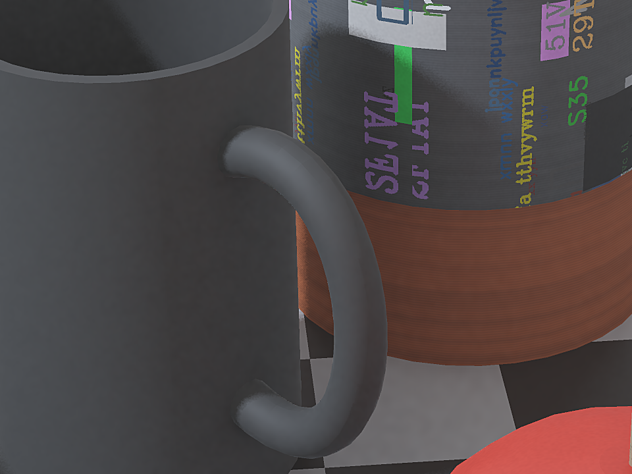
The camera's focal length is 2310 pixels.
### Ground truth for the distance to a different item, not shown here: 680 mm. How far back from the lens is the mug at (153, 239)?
433 mm

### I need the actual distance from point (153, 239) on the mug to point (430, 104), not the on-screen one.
81 mm

